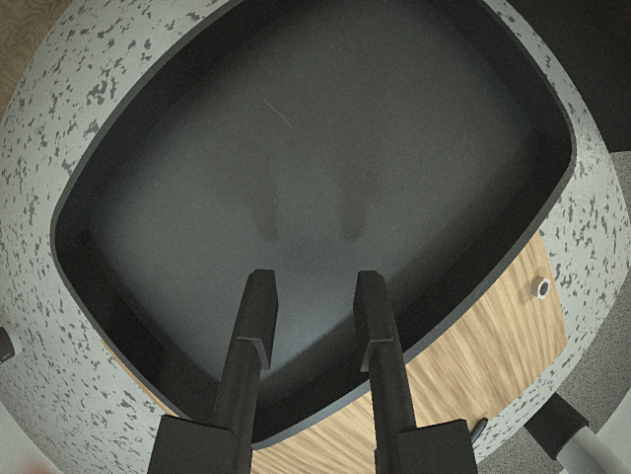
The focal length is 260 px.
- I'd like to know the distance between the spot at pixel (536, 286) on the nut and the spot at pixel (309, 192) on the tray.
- 18.1 cm
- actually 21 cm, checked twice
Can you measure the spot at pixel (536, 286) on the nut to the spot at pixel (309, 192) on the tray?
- 21 cm
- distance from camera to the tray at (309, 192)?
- 15.9 cm
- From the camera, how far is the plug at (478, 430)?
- 18.5 cm
